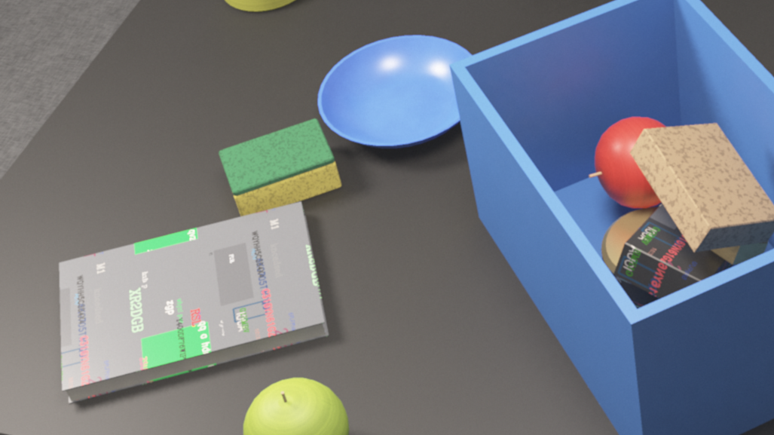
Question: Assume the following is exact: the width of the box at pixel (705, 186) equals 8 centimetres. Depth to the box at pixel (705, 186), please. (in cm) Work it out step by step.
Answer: Real size ~ 8.0 cm (as stated)
Endpoints: (666, 127), (745, 244)
Size in pixels = sqrt((745 - 666)**2 + (244 - 127)**2) = 141 px
Focal length ~ 1520 px
Distance from the camera = focal length * real size / size in pixels = 1520 * 8.0 / 141 = 86.2 cm
